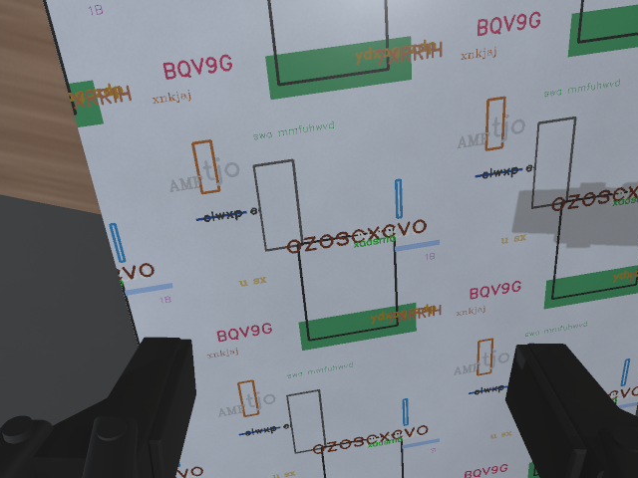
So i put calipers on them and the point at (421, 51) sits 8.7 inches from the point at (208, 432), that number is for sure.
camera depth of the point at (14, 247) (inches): 10
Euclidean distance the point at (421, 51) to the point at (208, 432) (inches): 8.7
